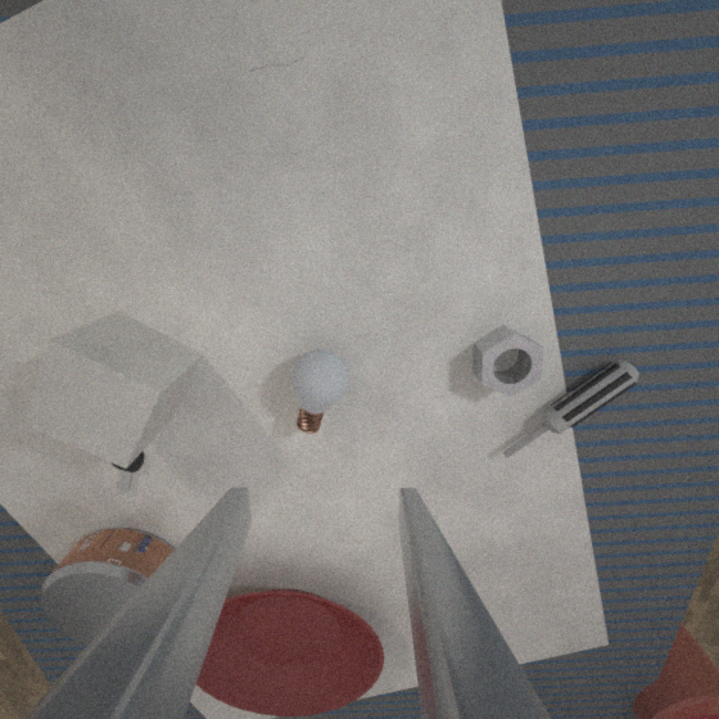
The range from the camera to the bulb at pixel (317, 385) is 18 cm.
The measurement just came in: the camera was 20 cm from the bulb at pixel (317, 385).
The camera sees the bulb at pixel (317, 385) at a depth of 20 cm.
